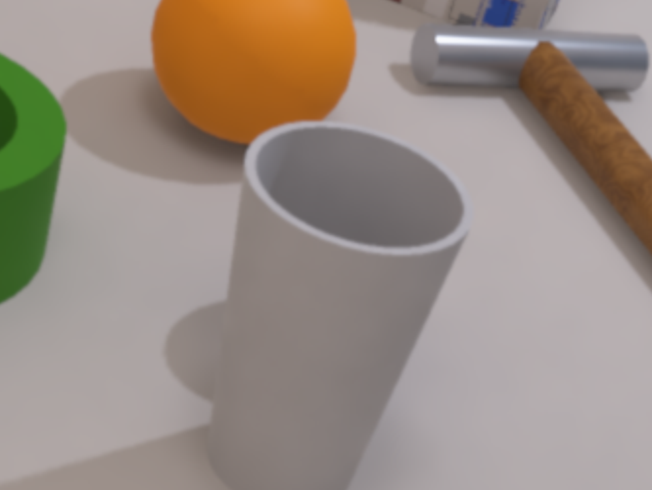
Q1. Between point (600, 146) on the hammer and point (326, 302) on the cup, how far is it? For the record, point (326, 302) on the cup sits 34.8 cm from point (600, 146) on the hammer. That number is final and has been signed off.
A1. 34.8 cm.

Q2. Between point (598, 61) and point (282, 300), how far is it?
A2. Approx. 43.9 cm.

